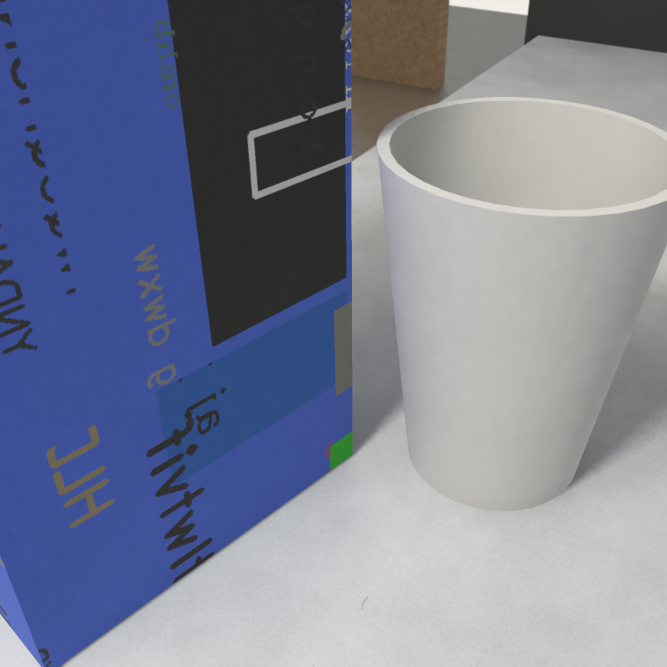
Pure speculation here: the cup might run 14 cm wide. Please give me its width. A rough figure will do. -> 6 cm
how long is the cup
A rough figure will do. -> 11 cm
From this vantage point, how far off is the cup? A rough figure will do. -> 17 cm
